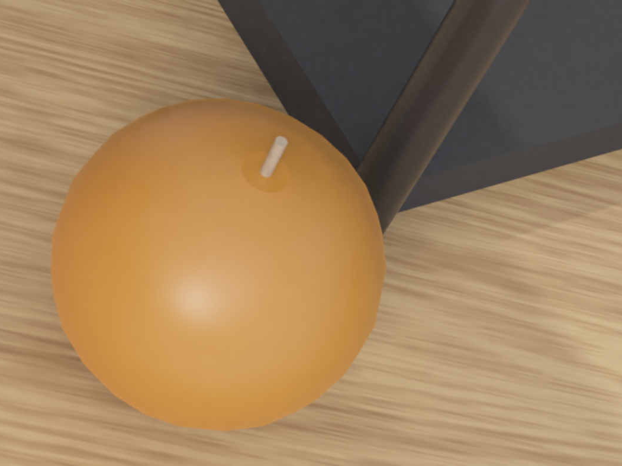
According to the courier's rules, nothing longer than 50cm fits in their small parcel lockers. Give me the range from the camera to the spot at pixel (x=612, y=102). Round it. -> Approx. 45cm.
